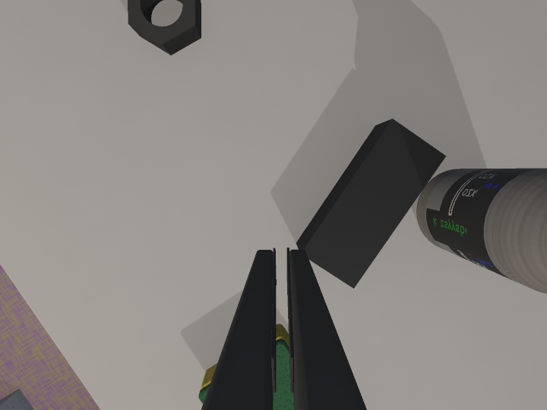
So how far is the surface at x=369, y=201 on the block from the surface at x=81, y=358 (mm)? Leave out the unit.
220
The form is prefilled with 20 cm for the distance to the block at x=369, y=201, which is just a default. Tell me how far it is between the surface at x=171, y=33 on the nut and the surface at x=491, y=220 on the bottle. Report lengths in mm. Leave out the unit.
196
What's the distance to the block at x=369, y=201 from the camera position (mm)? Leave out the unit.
209
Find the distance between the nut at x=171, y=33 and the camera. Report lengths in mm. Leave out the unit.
208
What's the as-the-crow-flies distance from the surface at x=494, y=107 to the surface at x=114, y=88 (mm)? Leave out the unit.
248
